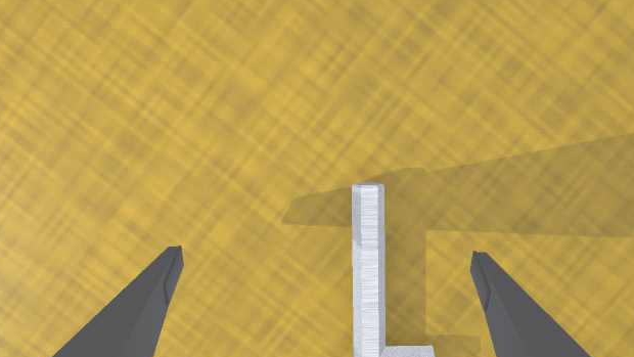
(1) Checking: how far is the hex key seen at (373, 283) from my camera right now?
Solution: Roughly 17.1 cm.
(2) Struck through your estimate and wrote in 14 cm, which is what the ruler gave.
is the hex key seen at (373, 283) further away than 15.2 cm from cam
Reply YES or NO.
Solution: NO.
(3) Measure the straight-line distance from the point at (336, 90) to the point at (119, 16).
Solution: Roughly 5.6 cm.
